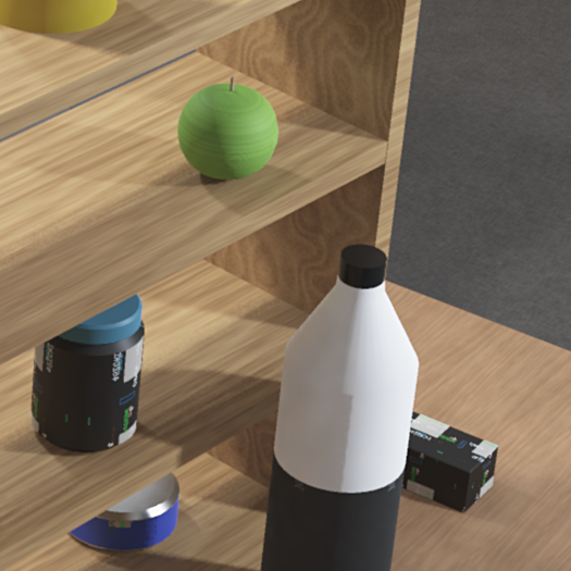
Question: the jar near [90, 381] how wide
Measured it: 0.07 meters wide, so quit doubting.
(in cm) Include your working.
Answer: Real span = 7.0 cm (your figure)
Answer: 7.0 cm
